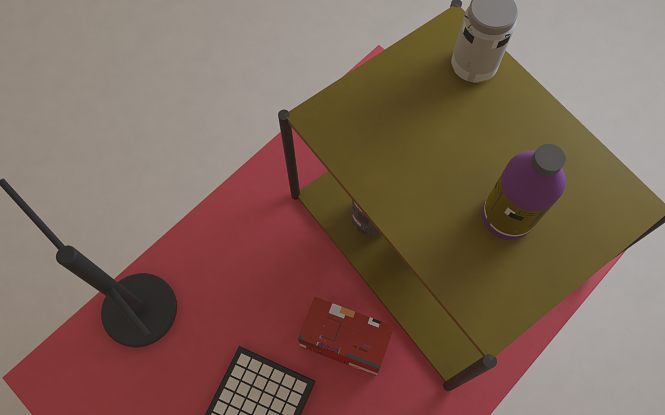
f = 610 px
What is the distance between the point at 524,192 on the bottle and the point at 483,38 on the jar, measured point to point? Roughly 8.4 inches.
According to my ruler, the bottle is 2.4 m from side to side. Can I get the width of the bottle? It looks closer to 2.4 inches, so I'd double-check that 2.4 m.
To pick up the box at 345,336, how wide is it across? Roughly 3.1 inches.
